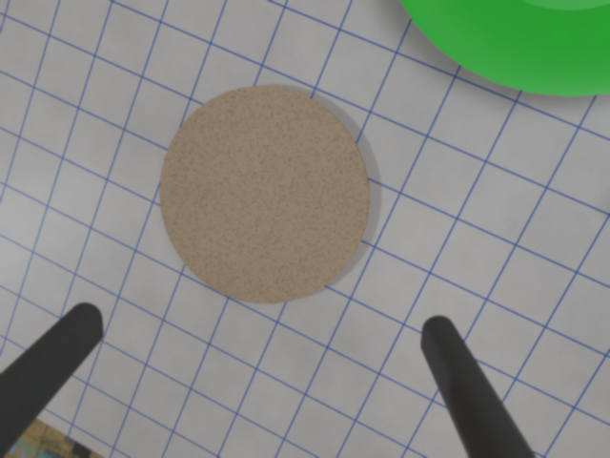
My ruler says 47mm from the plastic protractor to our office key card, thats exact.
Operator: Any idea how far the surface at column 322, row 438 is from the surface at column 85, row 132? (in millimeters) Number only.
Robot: 189
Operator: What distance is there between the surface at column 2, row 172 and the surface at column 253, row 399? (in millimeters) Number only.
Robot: 174
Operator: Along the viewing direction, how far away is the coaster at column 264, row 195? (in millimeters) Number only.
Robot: 232
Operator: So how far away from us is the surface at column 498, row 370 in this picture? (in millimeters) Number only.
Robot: 225
